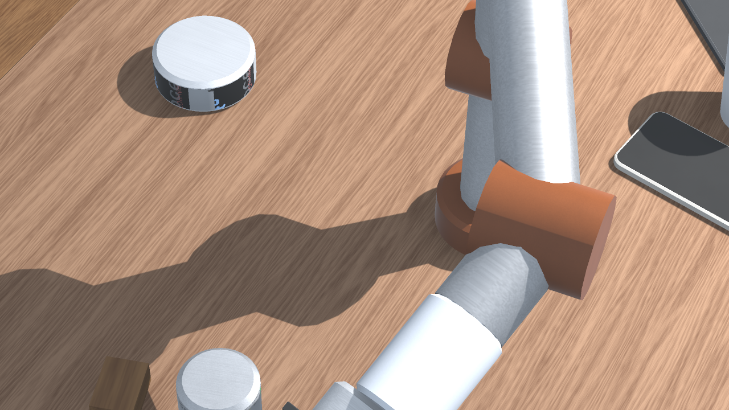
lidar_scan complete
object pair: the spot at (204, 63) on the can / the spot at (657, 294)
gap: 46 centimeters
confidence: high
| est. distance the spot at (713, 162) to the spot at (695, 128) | 4.3 centimeters. |
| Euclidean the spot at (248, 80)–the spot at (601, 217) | 55.1 centimeters. |
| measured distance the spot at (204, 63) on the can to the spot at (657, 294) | 46 centimeters. |
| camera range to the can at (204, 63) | 152.9 centimeters. |
